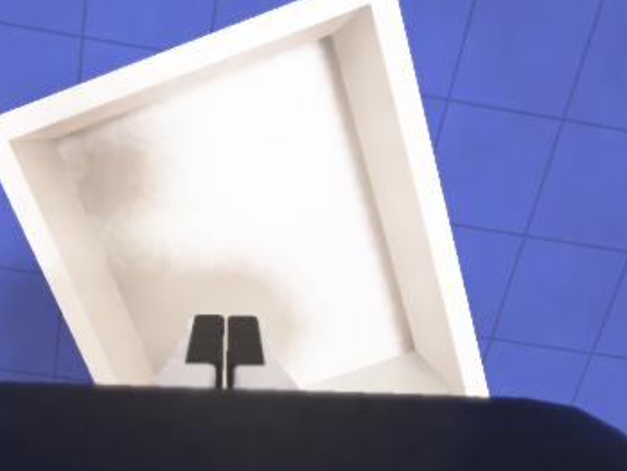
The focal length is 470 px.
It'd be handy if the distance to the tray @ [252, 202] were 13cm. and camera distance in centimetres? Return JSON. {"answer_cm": 18.5}
